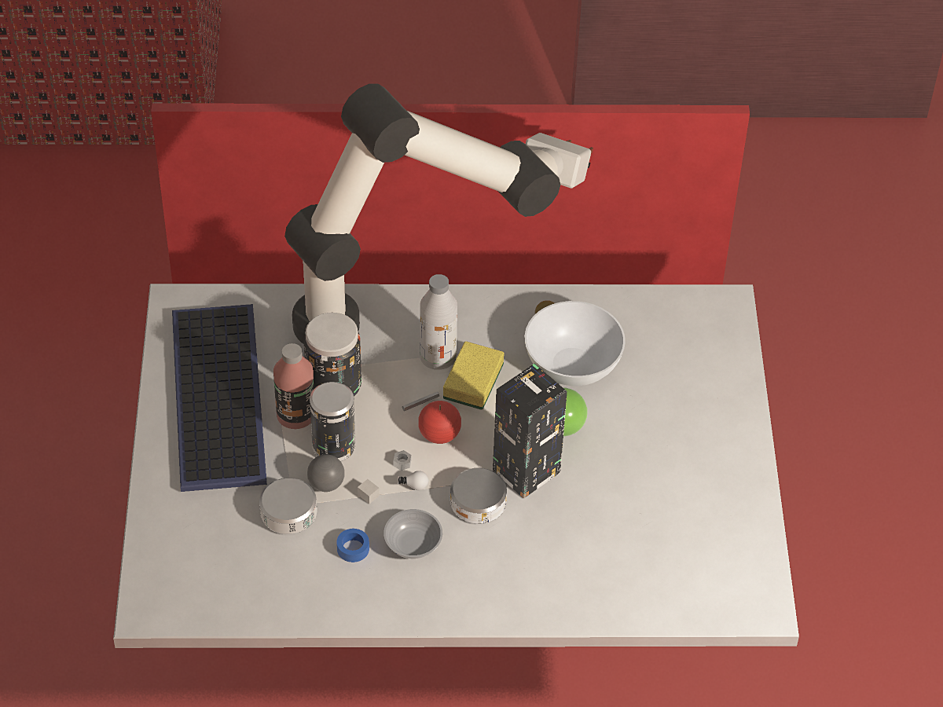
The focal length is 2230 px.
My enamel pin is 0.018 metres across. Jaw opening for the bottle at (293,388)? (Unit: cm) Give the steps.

Distance ≈ 338.0 cm
Edges: (274, 387), (313, 385)
Size in the image = √((313 - 274)² + (387 - 385)²) = 39 px
Actual size = distance × size in the image / focal length = 338.0 × 39 / 2230 = 5.9 cm
